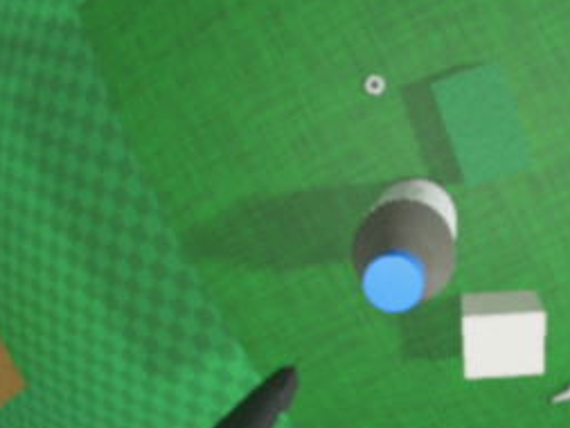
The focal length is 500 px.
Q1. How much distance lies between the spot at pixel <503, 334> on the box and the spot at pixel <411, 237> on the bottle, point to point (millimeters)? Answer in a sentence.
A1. As the crow flies, the spot at pixel <503, 334> on the box to the spot at pixel <411, 237> on the bottle is 150 millimetres.

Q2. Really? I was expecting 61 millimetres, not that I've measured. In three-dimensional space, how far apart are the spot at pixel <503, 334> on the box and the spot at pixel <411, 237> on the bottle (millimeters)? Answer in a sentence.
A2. The segment joining the spot at pixel <503, 334> on the box and the spot at pixel <411, 237> on the bottle has a length of 150 millimetres.

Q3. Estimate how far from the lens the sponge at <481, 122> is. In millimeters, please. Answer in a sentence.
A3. Measured from the camera, the sponge at <481, 122> is 348 millimetres away.

